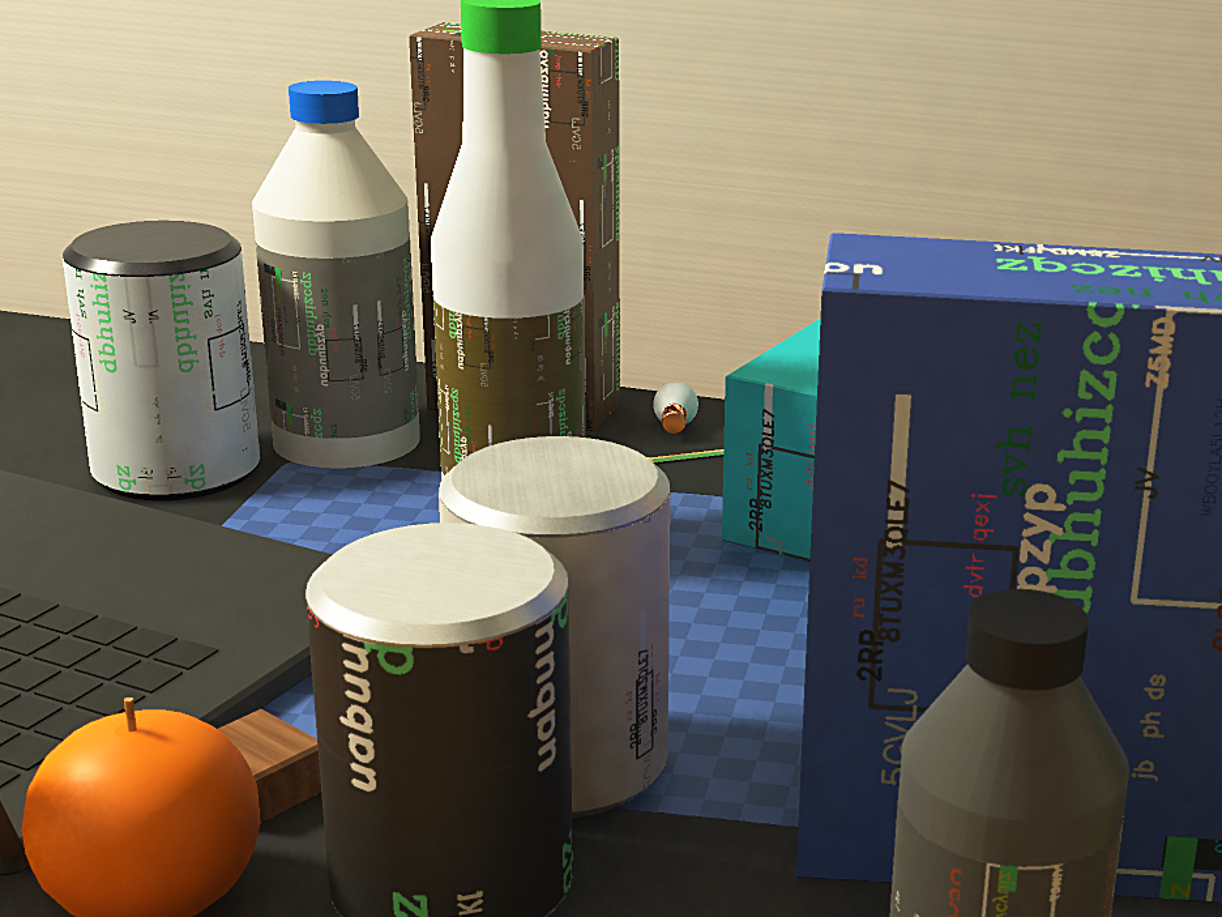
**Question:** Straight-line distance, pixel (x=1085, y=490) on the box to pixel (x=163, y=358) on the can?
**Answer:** approx 17.8 inches

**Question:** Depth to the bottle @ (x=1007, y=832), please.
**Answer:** That's 18.1 inches.

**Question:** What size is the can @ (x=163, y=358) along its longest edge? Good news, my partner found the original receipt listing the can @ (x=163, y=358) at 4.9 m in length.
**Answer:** It looks closer to 4.9 inches, so I'd double-check that 4.9 m.

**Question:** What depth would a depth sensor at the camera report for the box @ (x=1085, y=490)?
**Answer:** 21 inches.

